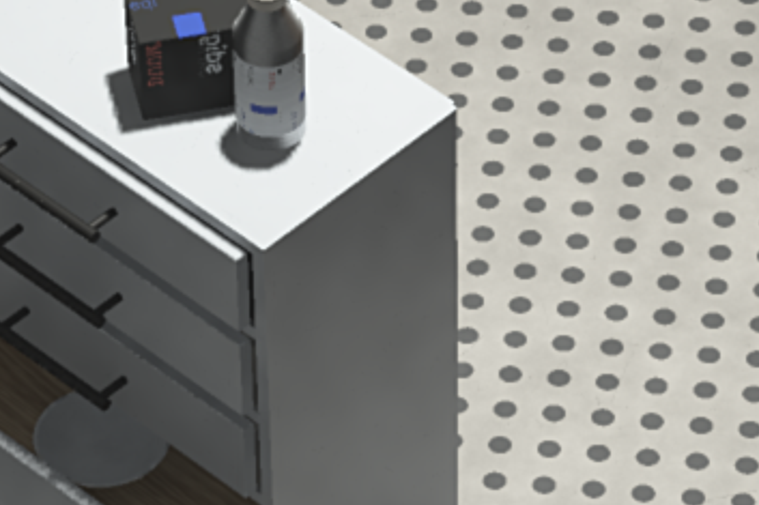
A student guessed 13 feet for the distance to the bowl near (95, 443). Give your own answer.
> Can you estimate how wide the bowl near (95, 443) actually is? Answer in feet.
Around 0.3 feet, I'd say.
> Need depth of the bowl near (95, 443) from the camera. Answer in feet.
Roughly 14.9 feet from the viewpoint.
